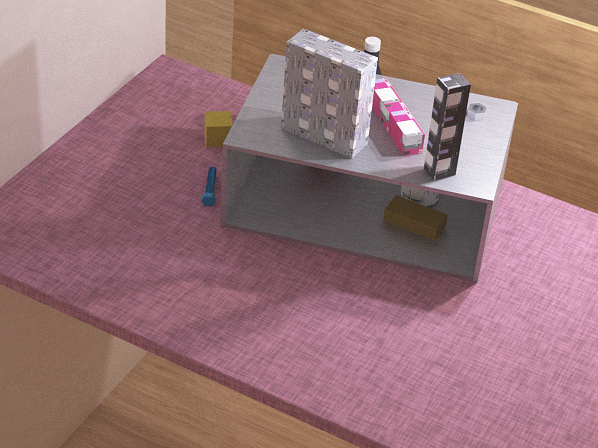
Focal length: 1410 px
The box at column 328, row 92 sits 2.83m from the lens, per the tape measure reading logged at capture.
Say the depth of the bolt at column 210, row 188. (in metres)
3.1m

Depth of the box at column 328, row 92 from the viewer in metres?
2.83m

